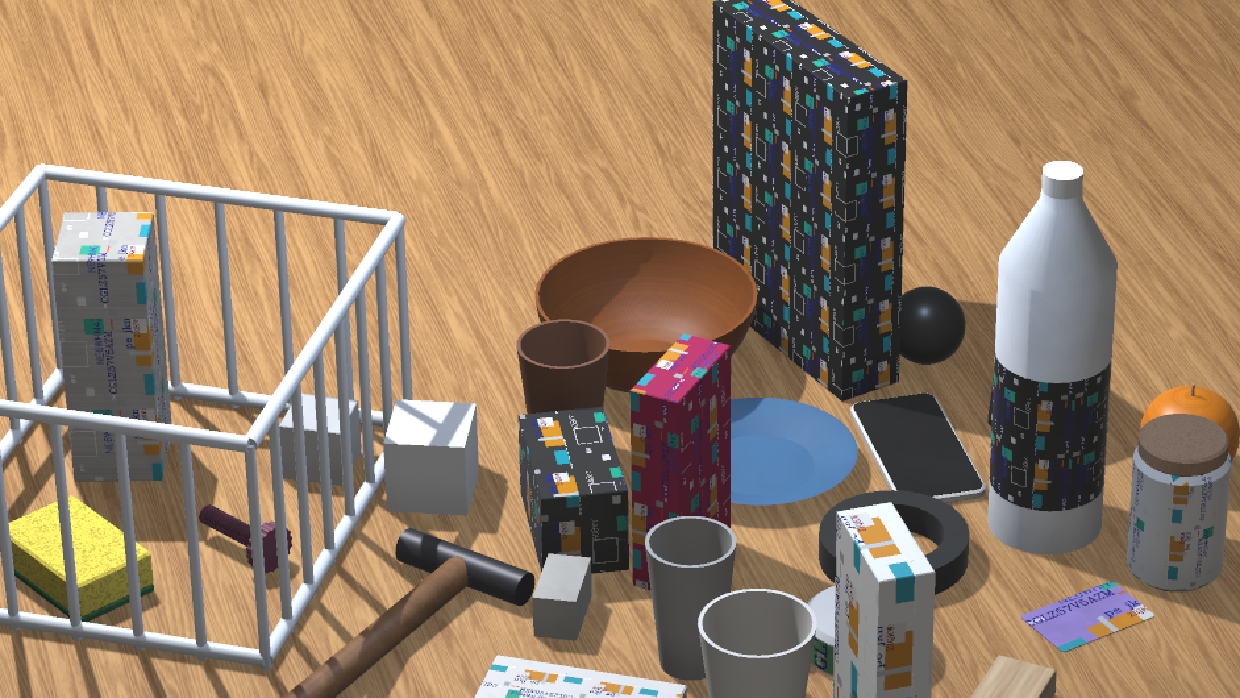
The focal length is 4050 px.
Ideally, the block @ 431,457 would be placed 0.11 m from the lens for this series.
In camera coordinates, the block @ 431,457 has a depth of 3.11 m.
